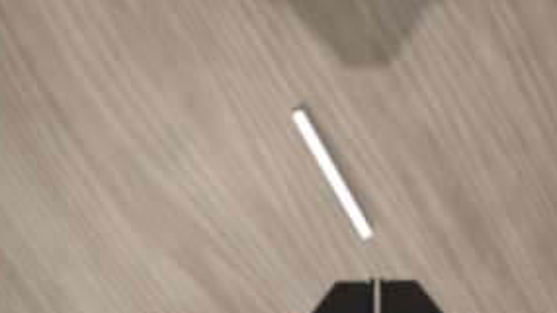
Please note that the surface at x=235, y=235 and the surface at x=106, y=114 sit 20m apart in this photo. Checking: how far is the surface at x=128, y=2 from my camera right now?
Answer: 0.229m
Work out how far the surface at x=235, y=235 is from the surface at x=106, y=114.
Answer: 20m can't be right. It looks like about 0.081m.
